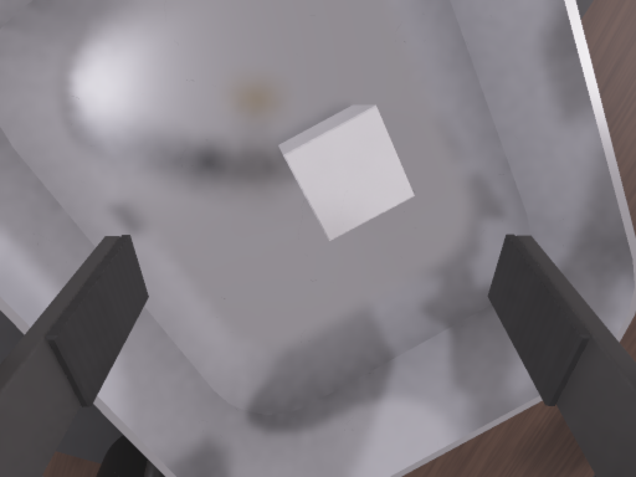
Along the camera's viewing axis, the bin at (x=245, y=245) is 23.7 centimetres out.
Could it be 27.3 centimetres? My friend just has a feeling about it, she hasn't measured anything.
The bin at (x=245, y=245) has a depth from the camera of 23.7 centimetres.
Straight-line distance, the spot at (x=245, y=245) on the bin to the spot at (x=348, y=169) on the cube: 8.5 centimetres.
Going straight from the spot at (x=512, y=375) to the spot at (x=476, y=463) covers 15.5 centimetres.
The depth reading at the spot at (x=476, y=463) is 32.9 centimetres.
